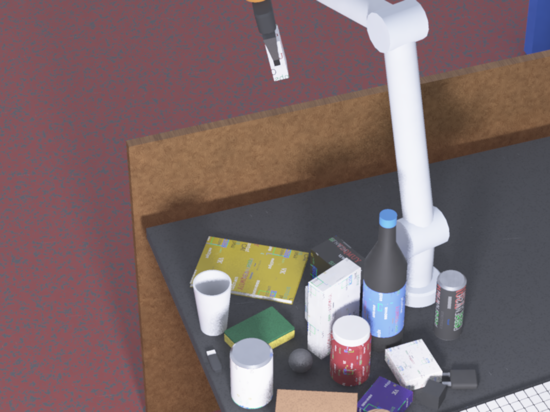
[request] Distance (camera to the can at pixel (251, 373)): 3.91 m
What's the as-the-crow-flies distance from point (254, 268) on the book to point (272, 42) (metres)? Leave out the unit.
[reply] 0.54
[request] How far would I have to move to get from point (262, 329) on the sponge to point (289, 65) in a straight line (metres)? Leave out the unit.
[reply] 2.24
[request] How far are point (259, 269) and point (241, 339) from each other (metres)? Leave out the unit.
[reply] 0.25
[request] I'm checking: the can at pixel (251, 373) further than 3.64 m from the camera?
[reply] yep
